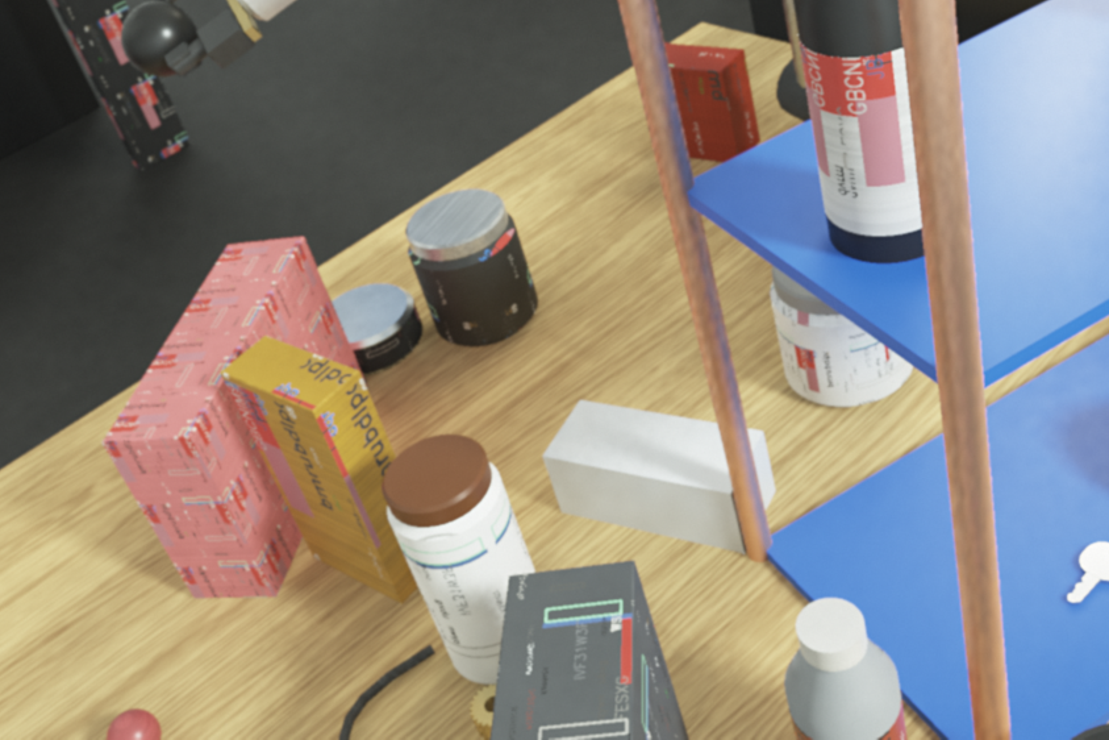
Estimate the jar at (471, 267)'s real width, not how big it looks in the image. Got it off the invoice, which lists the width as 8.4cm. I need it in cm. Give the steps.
True size = 8.4 cm (given)
No estimate is needed, so the answer is 8.4 cm.
